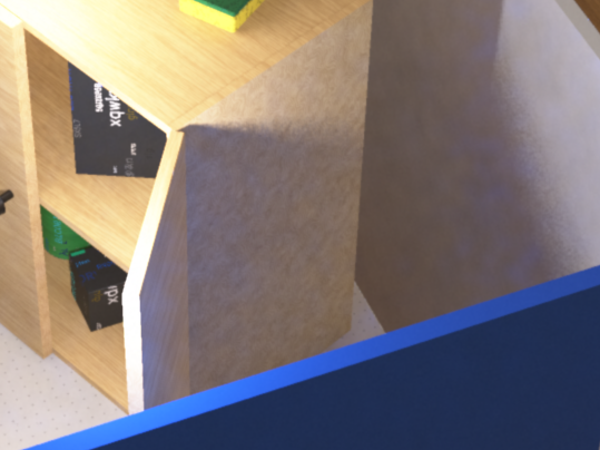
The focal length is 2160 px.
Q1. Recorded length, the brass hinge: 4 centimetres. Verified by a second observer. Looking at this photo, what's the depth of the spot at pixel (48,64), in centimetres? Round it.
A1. About 241 centimetres.

